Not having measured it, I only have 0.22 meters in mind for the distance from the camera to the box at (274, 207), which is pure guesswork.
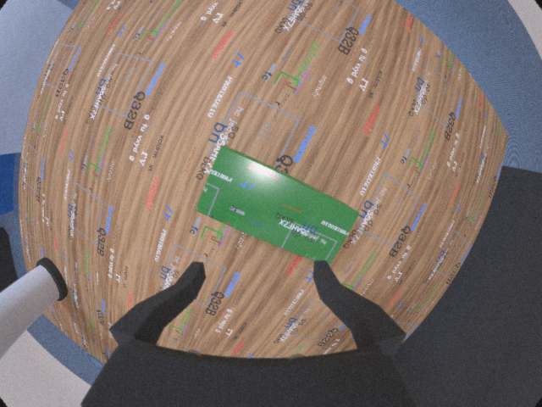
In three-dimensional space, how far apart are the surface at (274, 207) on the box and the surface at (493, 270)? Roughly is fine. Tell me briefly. Close to 0.52 meters.
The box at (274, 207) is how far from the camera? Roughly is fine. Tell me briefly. Its depth is about 0.16 meters.
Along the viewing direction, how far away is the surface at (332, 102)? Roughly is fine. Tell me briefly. About 0.19 meters.
